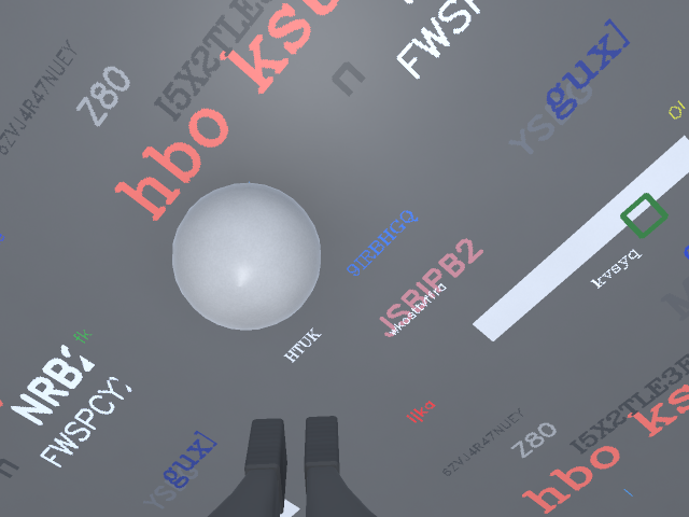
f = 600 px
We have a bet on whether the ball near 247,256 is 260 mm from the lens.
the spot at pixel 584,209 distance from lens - 260 mm
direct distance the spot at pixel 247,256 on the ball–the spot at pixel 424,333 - 111 mm
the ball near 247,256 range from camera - 205 mm
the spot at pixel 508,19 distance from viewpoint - 227 mm
